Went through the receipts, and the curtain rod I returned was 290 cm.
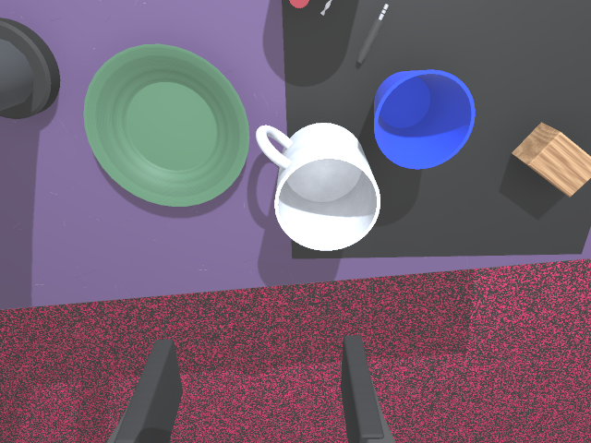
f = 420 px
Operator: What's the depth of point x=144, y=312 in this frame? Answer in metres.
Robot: Seen from the camera, point x=144, y=312 lies at a depth of 1.386 m.
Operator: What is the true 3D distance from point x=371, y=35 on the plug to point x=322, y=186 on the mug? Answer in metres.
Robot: Measured point to point, point x=371, y=35 on the plug and point x=322, y=186 on the mug are 0.157 m apart.
